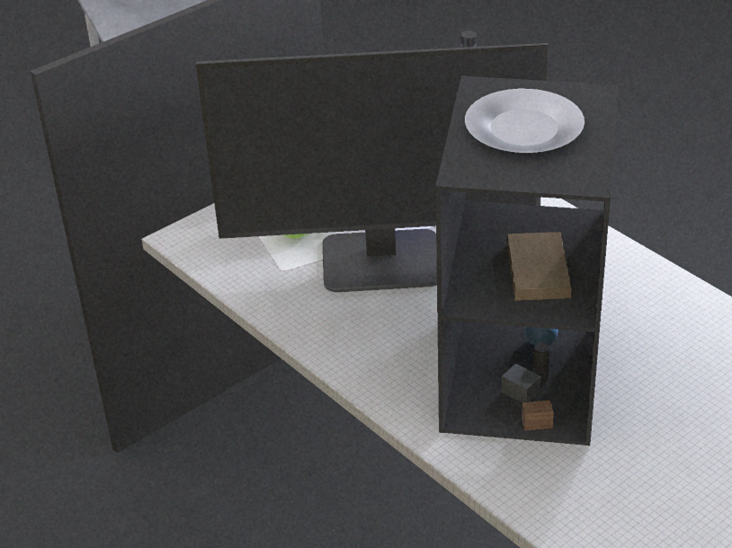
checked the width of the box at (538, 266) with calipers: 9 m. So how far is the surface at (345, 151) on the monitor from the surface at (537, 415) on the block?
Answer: Around 59 cm
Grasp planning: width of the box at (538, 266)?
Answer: That 9 m doesn't fit this picture. I'd estimate 9 cm.
